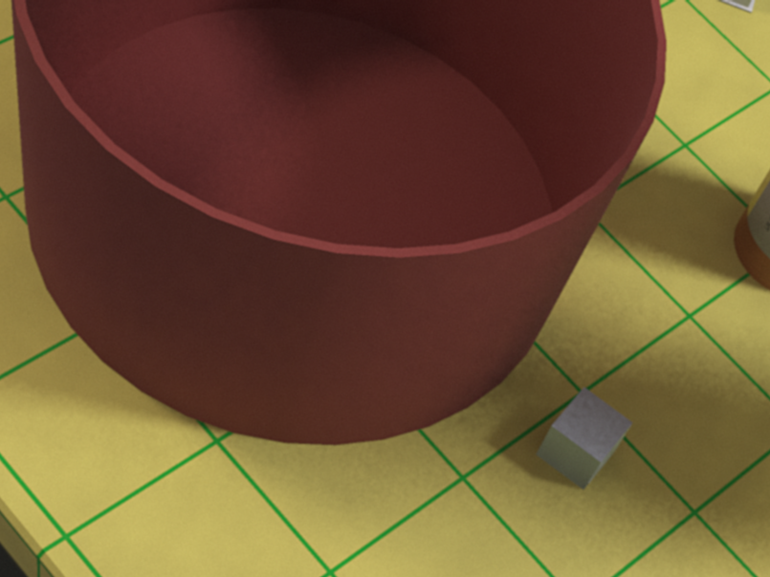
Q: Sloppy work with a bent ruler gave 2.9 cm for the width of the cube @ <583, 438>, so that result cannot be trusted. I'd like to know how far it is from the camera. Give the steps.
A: True span ≈ 2.2 cm
Edges: (558, 419), (609, 457)
Span in the image = √((609 - 558)² + (457 - 419)²) = 64 px
Focal length ≈ 1610 px
Distance = focal length · true span / span in the image = 1610 · 2.2 / 64 = 55.3 cm
